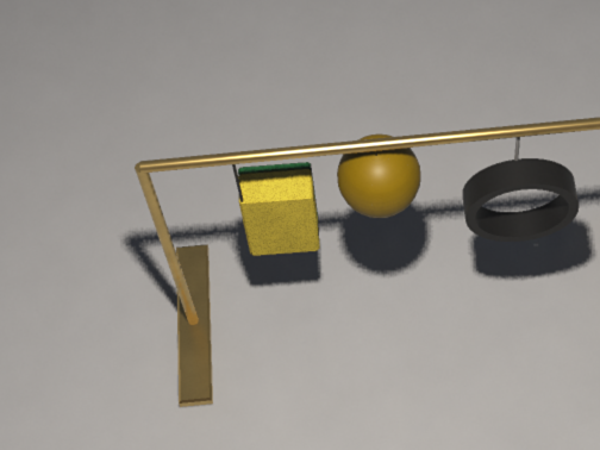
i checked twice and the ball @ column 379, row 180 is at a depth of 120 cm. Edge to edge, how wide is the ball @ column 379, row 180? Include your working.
Distance from the camera ~ 120.0 cm (as stated)
Opposite edges: (339, 188), (420, 180)
Size in the image = sqrt((420 - 339)**2 + (188 - 180)**2) = 81 px
Focal length ~ 1420 px
Real size = distance from the camera * size in the image / focal length = 120.0 * 81 / 1420 = 6.8 cm
